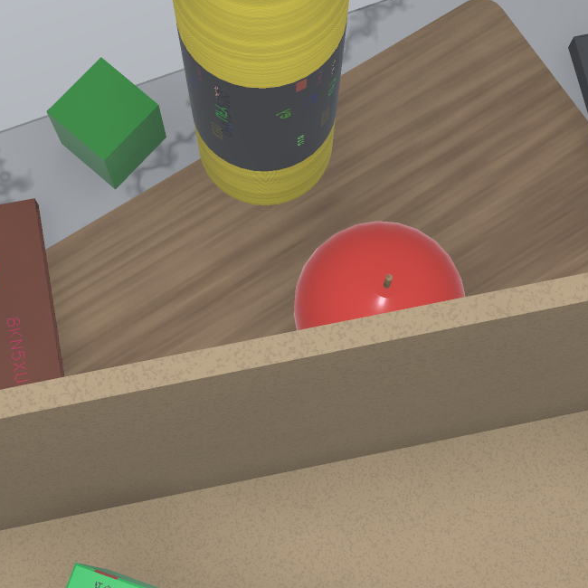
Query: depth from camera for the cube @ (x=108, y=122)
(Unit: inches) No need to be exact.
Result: around 18 inches
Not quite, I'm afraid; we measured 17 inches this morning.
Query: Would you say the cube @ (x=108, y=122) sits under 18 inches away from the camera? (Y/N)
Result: Y
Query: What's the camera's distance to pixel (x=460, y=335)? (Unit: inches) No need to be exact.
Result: around 10 inches
